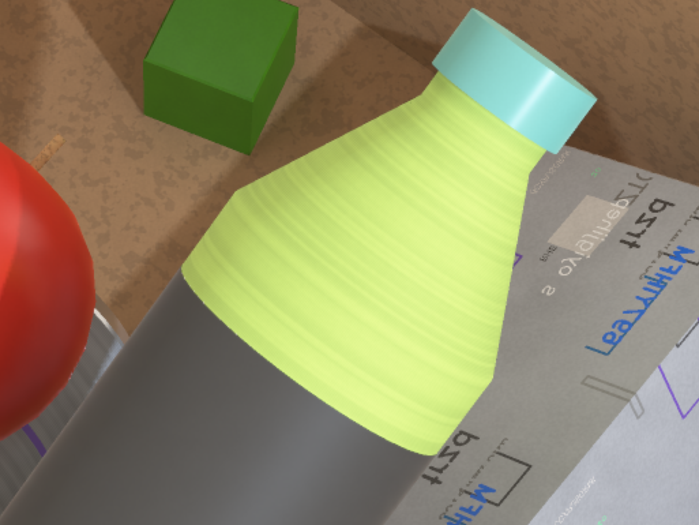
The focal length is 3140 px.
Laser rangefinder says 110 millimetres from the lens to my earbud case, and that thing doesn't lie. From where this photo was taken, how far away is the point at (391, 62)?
Approximately 815 millimetres

